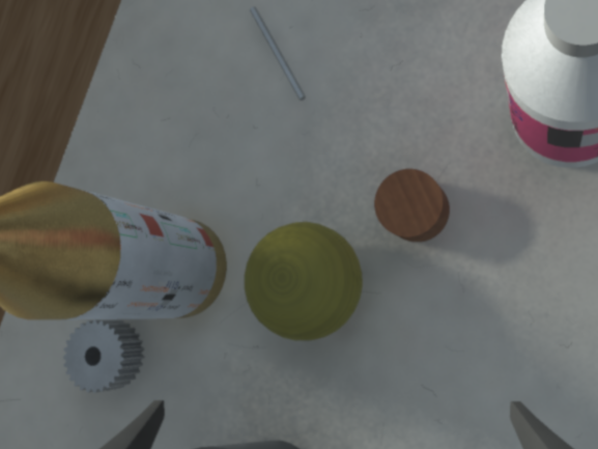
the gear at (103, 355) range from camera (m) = 0.431
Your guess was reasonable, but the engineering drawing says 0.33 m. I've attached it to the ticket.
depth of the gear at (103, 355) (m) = 0.33
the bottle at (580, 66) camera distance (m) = 0.202
